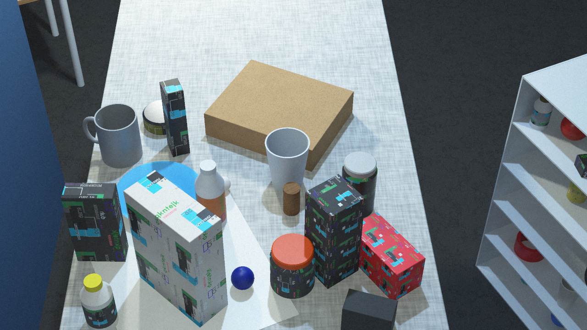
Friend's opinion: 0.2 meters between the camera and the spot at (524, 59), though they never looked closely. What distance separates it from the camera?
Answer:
3.55 meters
